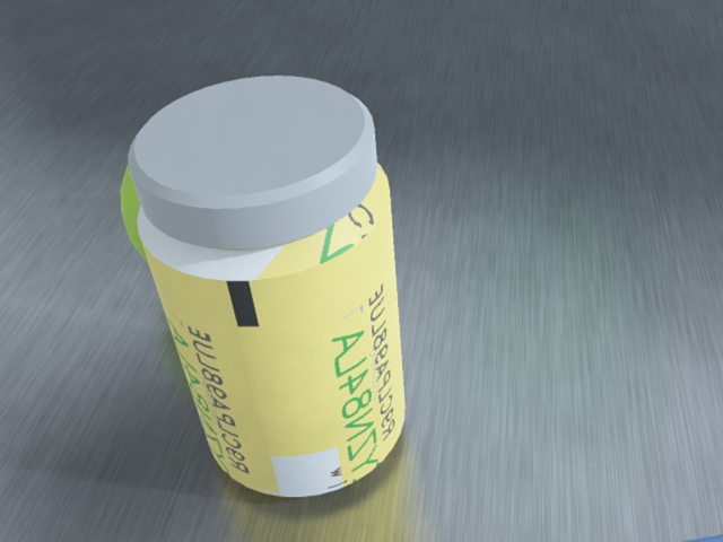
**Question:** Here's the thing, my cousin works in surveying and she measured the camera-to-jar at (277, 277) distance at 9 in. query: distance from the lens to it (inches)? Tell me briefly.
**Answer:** Along the camera's viewing axis, the jar at (277, 277) is 9 in out.

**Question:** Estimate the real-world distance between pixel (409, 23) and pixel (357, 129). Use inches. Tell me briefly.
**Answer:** In the real scene, pixel (409, 23) and pixel (357, 129) are separated by 17.1 in, point to point.

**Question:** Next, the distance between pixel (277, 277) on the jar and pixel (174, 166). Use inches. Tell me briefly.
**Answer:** From pixel (277, 277) on the jar to pixel (174, 166) it is 1.7 in.

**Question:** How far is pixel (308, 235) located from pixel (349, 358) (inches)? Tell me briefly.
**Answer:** The 3D distance between pixel (308, 235) and pixel (349, 358) comes to 2.1 in.

